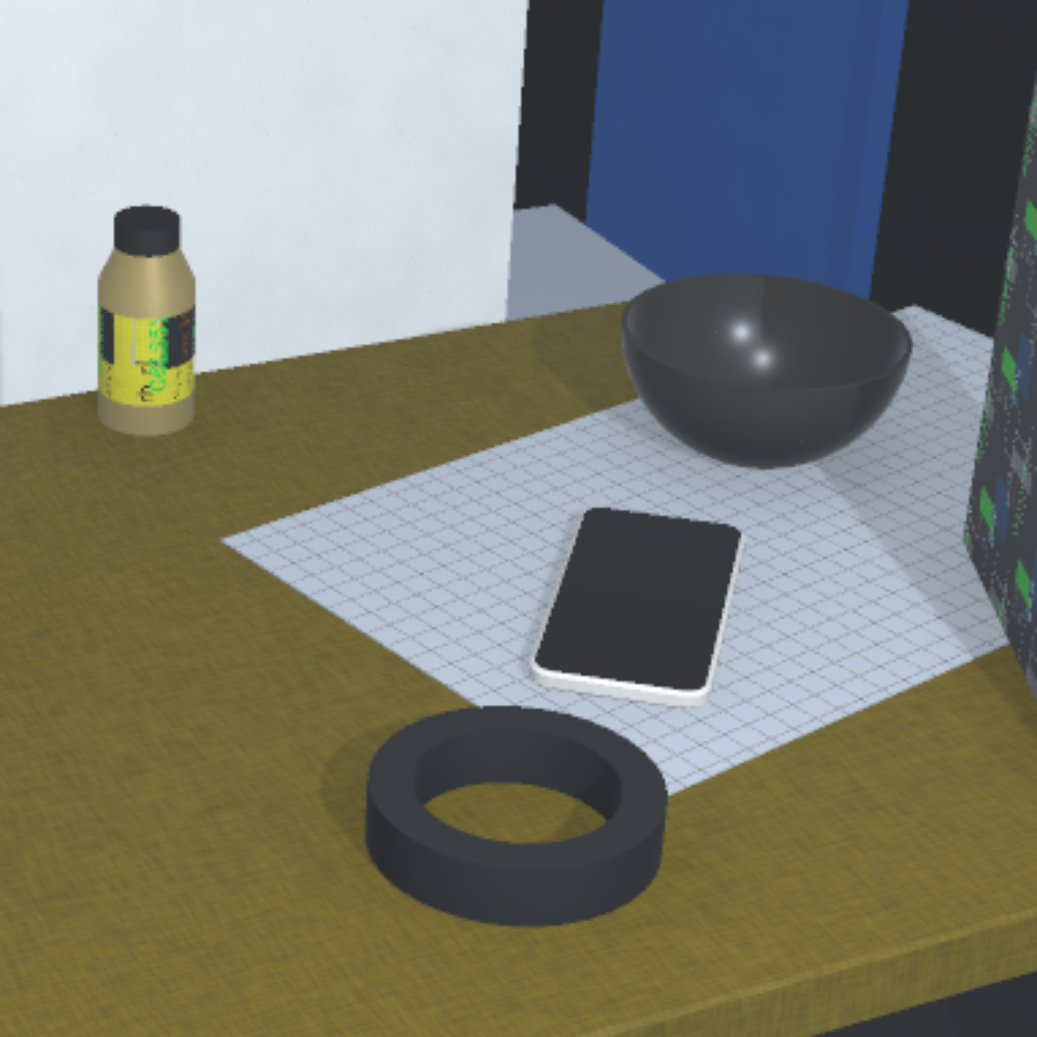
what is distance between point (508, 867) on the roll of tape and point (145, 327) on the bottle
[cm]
approx. 40.5cm
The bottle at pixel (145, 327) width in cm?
approx. 4.3cm
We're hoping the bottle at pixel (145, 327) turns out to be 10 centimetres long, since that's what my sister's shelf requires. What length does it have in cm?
approx. 10.4cm
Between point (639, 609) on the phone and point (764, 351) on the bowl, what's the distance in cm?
approx. 24.4cm
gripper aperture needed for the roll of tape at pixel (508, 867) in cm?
approx. 10.5cm
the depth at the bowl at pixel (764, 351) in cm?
approx. 139.5cm
